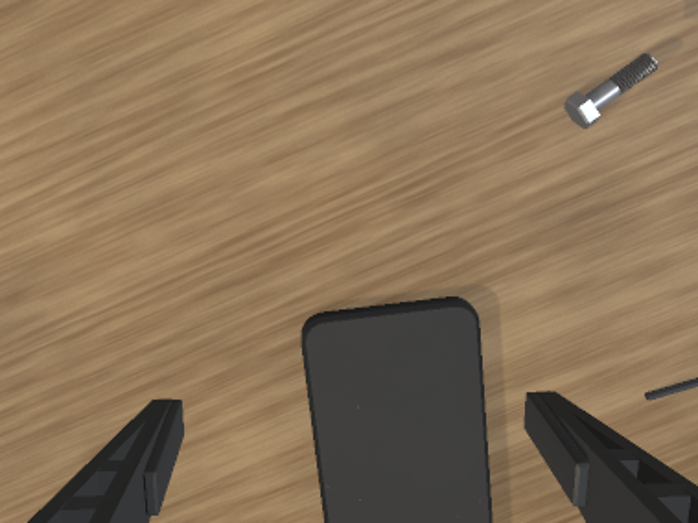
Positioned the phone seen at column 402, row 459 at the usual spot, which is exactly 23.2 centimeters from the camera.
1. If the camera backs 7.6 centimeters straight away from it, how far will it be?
30.8 centimeters
